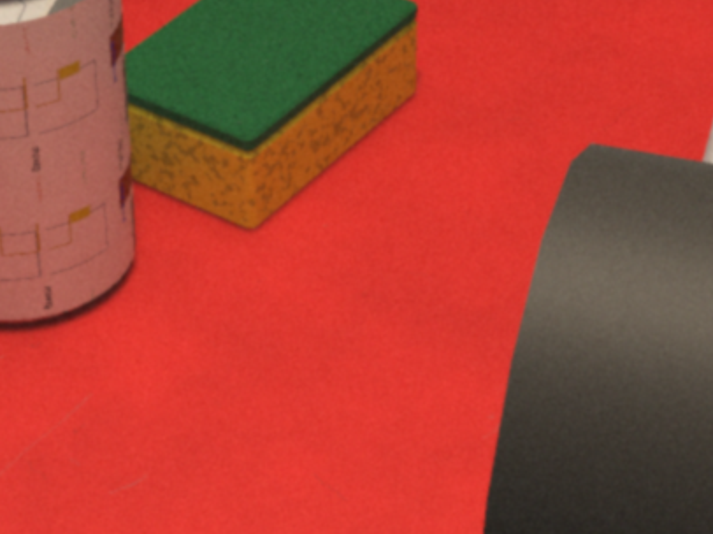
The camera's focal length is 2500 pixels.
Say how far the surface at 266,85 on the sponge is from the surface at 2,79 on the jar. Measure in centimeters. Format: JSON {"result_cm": 12.4}
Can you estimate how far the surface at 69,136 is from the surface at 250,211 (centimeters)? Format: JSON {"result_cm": 9.2}
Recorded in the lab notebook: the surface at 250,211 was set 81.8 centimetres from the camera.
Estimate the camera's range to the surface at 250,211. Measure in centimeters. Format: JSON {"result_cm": 81.8}
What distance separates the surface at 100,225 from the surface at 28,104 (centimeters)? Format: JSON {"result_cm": 5.8}
